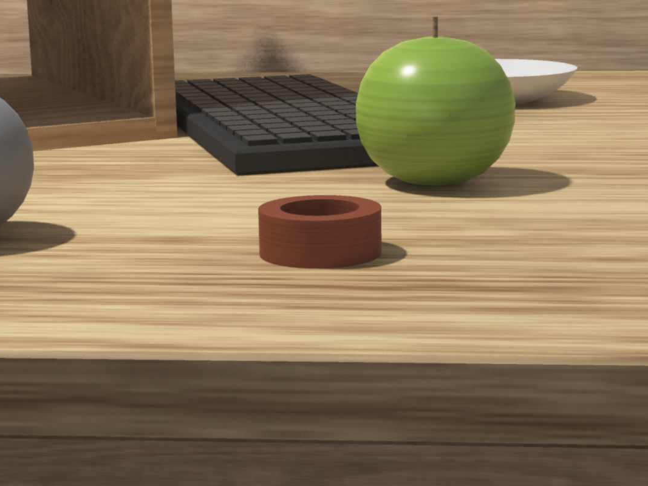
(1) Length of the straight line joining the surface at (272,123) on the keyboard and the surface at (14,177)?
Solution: roughly 243 millimetres
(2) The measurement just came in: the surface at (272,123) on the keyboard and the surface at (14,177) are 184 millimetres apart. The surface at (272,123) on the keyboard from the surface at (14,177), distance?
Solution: 184 millimetres
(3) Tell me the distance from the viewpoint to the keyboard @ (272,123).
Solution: roughly 598 millimetres
